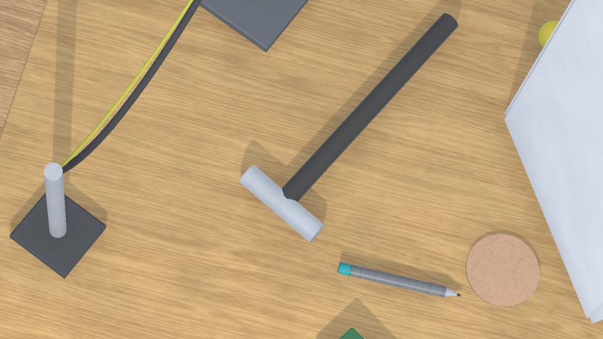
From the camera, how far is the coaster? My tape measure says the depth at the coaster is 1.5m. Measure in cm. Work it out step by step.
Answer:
Depth ≈ 150.0 cm (as stated)
Answer: 150.0 cm
